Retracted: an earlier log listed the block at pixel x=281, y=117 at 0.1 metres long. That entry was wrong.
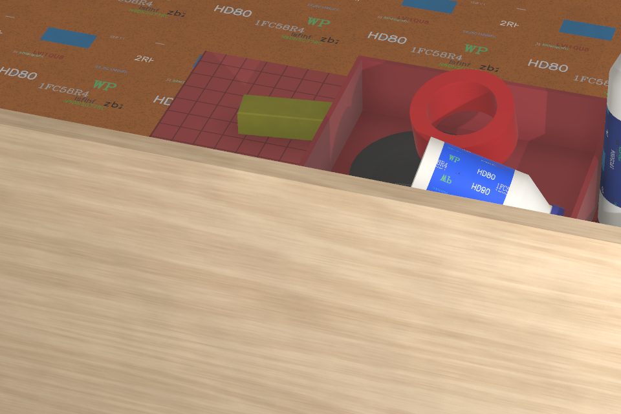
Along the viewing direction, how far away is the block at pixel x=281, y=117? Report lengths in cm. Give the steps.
Actual span ≈ 9.6 cm
Endpoints: (237, 113), (321, 121)
Span in pixels = √((321 - 237)² + (121 - 113)²) = 84 px
Focal length ≈ 2150 px
Depth = focal length × actual span / span in pixels = 2150 × 9.6 / 84 = 245.7 cm
